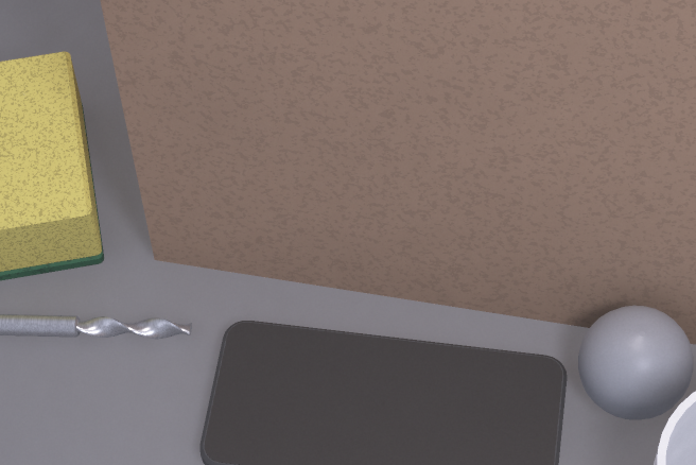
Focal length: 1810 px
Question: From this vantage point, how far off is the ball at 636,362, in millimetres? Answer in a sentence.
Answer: Seen from the camera, the ball at 636,362 lies at a depth of 701 mm.

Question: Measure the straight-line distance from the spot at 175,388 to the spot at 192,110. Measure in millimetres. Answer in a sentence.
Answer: From the spot at 175,388 to the spot at 192,110 it is 127 mm.

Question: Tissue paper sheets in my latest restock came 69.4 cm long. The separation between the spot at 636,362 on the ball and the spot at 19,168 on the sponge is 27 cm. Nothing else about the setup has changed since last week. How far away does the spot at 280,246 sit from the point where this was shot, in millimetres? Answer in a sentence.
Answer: Along the camera's viewing axis, the spot at 280,246 is 757 mm out.

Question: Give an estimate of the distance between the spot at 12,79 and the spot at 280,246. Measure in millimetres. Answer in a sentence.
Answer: The Euclidean distance from the spot at 12,79 to the spot at 280,246 measures 143 mm.

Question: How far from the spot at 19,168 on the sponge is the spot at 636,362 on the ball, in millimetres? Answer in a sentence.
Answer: The Euclidean distance from the spot at 636,362 on the ball to the spot at 19,168 on the sponge measures 270 mm.

